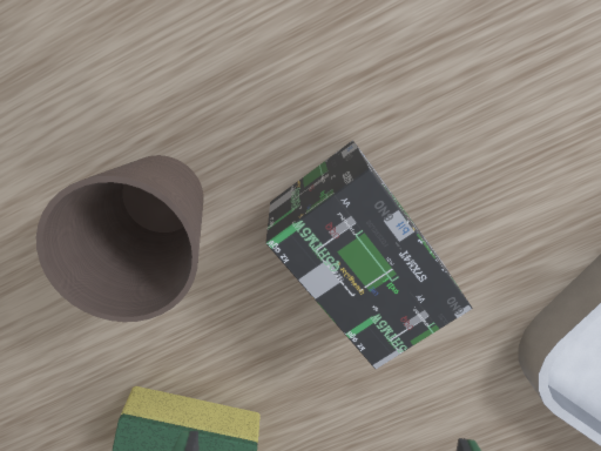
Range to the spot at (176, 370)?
Roughly 15 inches
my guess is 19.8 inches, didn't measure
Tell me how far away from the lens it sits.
Roughly 15 inches
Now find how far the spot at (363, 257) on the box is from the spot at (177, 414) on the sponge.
Roughly 7.8 inches
